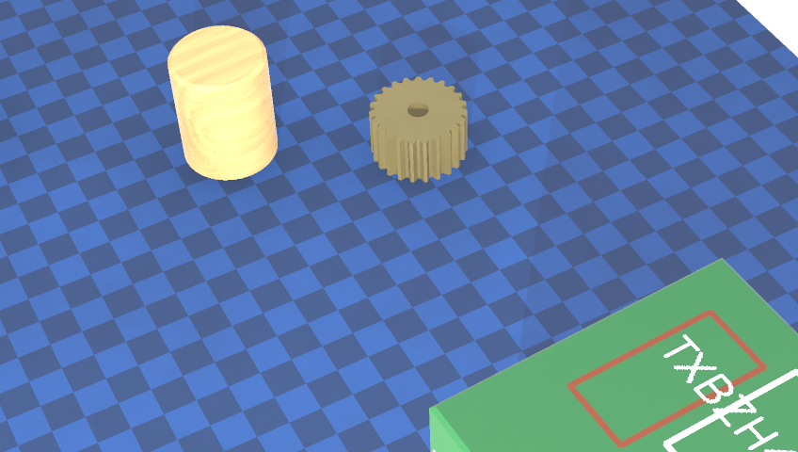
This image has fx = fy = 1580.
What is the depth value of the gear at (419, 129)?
57.5 cm
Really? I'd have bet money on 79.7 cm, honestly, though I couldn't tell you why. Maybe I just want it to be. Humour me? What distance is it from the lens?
57.5 cm
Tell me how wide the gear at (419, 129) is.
3.5 cm
